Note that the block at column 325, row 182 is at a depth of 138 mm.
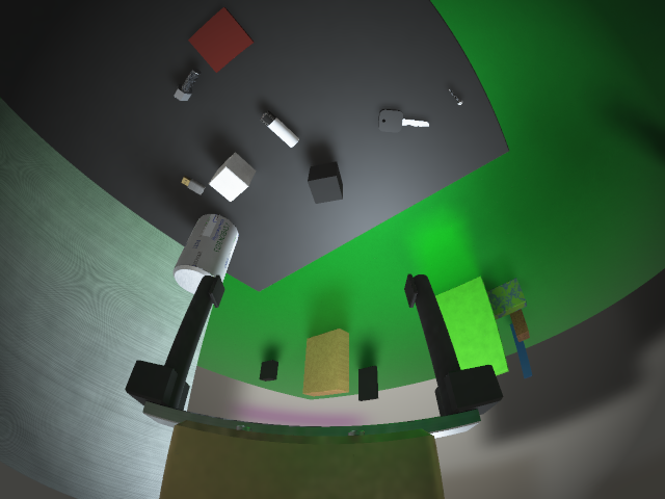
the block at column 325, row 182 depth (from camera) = 138 mm
